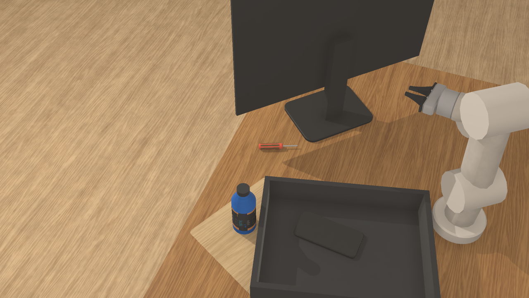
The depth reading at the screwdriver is 1.52 metres.
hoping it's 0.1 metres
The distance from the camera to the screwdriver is 1.52 metres.
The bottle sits 1.27 metres from the camera.
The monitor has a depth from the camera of 1.43 metres.
